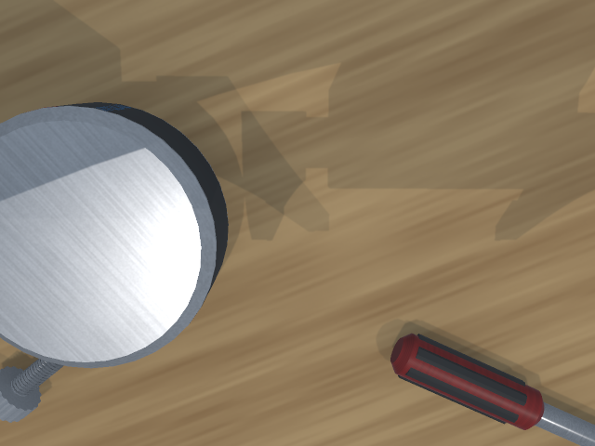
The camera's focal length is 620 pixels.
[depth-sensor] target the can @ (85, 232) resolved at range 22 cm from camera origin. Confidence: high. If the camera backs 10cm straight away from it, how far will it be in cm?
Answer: That would be 32cm.
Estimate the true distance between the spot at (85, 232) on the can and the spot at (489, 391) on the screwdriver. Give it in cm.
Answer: It comes to 16.9cm.
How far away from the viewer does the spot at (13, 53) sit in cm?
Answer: It's 24.6cm away.
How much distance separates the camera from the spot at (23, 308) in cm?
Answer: That's 22.7cm.
